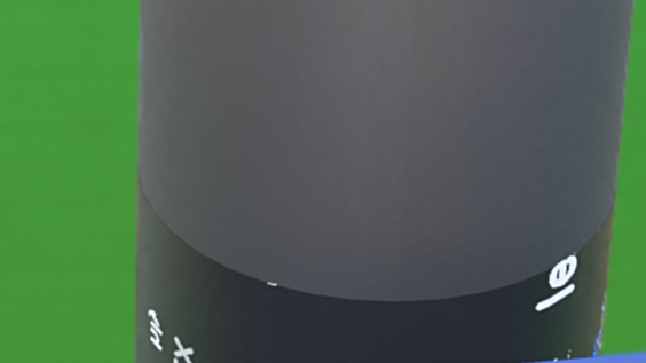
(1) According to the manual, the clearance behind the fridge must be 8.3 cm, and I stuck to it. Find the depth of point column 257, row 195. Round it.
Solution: Roughly 62 cm.
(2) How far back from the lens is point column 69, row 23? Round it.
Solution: Roughly 181 cm.
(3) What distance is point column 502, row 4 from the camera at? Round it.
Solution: Roughly 60 cm.
